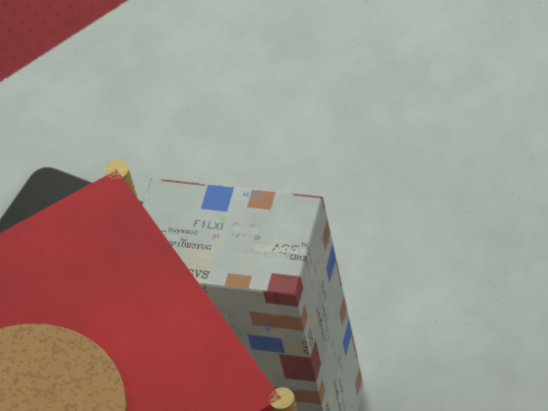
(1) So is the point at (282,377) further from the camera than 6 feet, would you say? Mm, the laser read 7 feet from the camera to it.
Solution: yes
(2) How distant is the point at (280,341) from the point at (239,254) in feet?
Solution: ~0.2 feet
